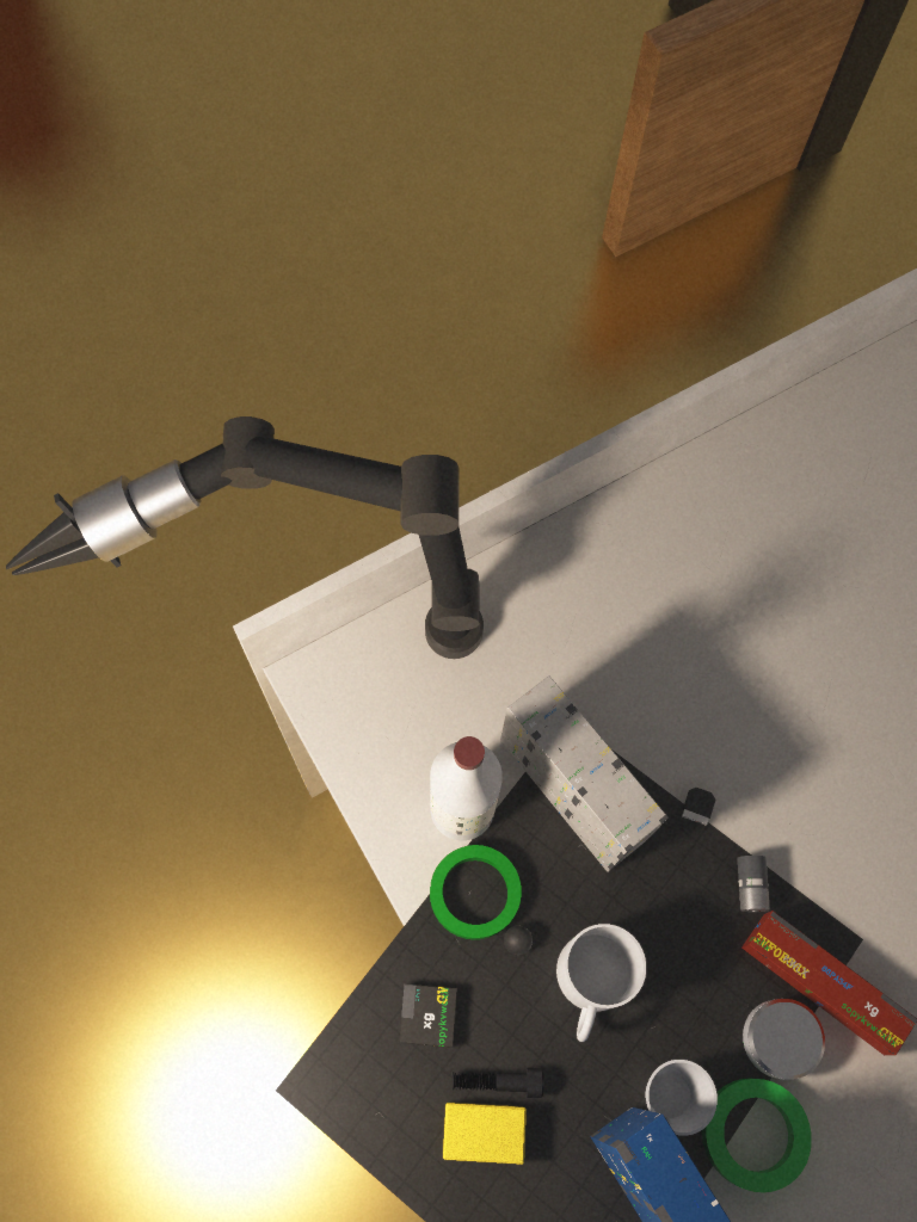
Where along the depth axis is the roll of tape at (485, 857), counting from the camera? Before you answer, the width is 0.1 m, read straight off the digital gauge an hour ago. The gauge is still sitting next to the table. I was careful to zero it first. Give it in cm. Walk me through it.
Real span = 10.0 cm (as stated)
Endpoints: (442, 859), (507, 924)
Span in the image = √((507 − 442)² + (924 − 859)²) = 92 px
Focal length ≈ 1300 px
Distance from the camera = focal length × real span / span in the image = 1300 × 10.0 / 92 = 141.3 cm
